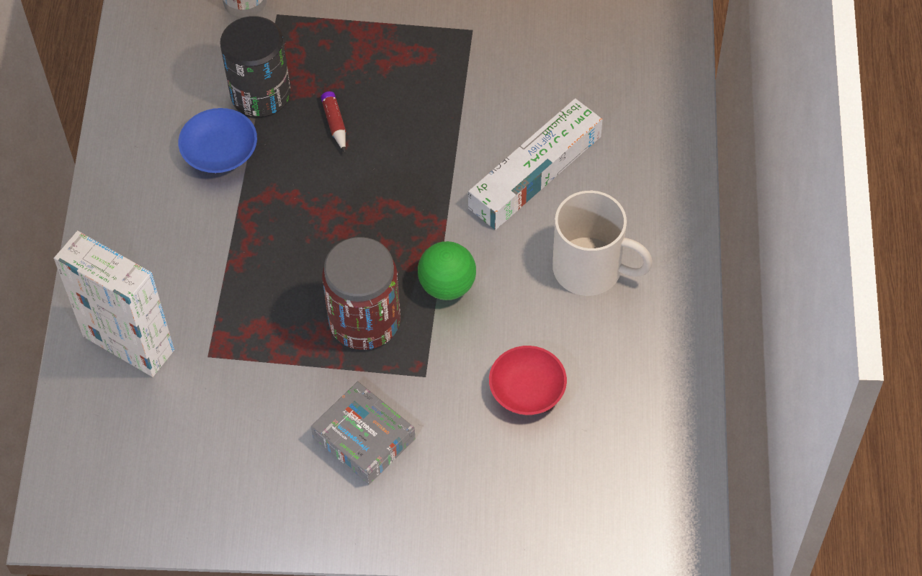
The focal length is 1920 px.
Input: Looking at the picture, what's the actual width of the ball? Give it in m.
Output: 0.06 metres wide.
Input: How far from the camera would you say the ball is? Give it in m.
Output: Close to 2.15 metres.
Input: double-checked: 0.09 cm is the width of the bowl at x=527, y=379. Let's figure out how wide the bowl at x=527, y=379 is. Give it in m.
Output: I think there's been a mix-up: it looks like 0.09 metres, not 0.09 cm.
